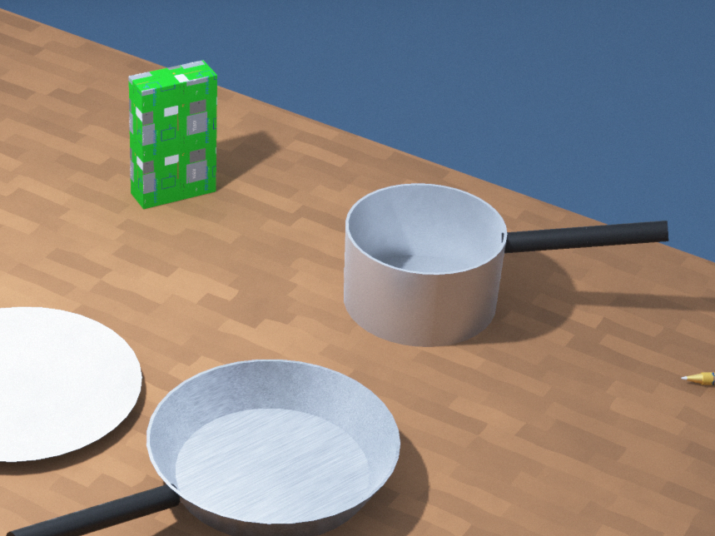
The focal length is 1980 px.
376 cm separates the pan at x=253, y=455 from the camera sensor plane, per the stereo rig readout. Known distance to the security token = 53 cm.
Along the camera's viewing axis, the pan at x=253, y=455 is 376 cm out.
